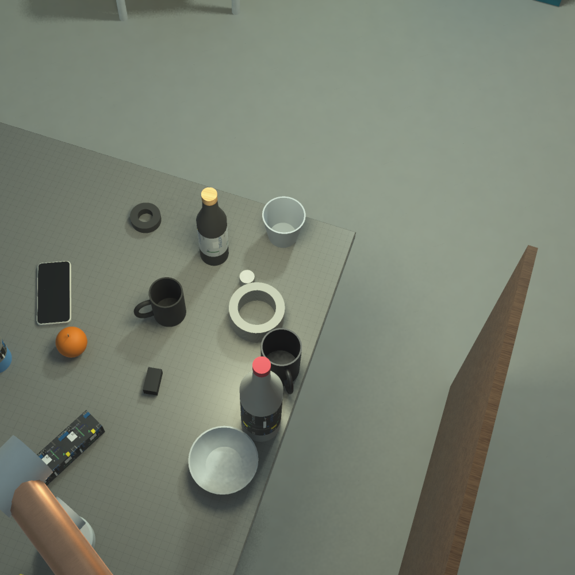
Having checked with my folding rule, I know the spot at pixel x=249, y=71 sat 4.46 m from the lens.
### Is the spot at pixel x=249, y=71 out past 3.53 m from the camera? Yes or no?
yes

